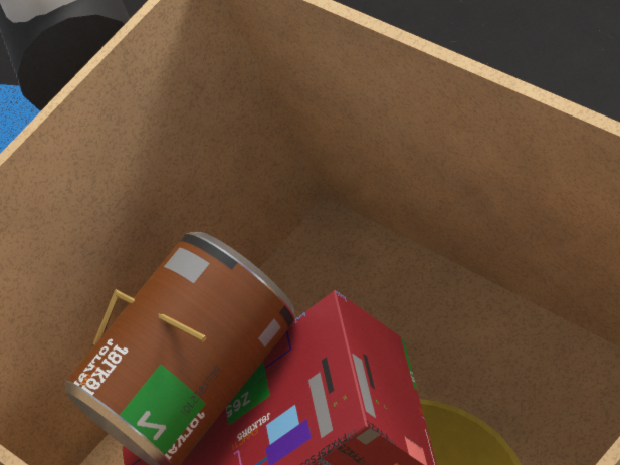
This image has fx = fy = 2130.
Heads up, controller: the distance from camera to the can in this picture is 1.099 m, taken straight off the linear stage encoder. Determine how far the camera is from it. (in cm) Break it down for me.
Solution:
Distance ≈ 109.9 cm (as stated)
So the depth is 109.9 cm.
